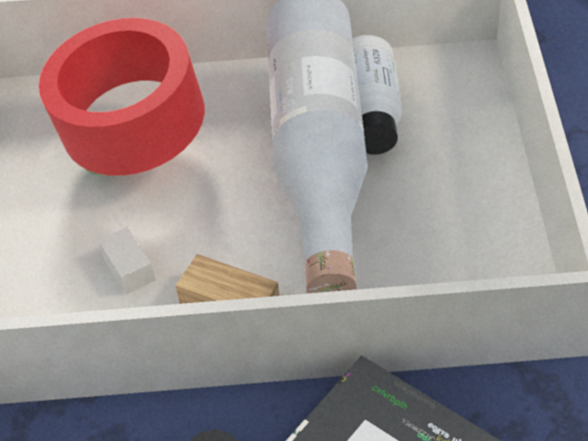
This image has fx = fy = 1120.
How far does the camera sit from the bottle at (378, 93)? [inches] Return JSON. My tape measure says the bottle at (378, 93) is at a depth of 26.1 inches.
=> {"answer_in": 26.1}
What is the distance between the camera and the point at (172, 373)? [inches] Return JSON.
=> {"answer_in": 22.5}
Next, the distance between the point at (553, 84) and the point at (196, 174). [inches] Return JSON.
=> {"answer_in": 9.3}
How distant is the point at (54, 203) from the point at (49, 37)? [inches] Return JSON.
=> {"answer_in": 4.7}
